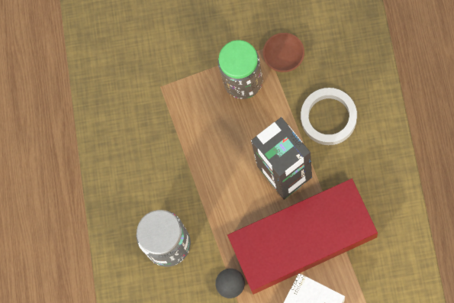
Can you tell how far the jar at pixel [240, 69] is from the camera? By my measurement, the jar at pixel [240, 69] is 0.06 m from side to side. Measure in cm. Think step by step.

True span ~ 6.0 cm, as given
Edge pixels: (220, 74), (259, 64)
Apparent span = sqrt((259 - 220)**2 + (74 - 64)**2) = 40 px
Focal length ~ 1280 px
Depth = focal length * true span / apparent span = 1280 * 6.0 / 40 = 192.0 cm
